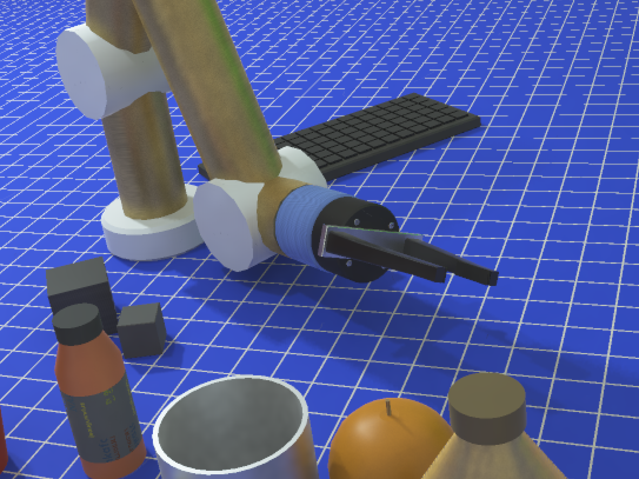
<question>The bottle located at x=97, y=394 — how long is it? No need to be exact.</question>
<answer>That's around 0.12 m.</answer>
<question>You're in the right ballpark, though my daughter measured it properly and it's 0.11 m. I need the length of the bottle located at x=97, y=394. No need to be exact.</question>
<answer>0.11 m, going by the figure you gave.</answer>
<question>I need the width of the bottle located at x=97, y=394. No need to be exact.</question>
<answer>0.04 m</answer>
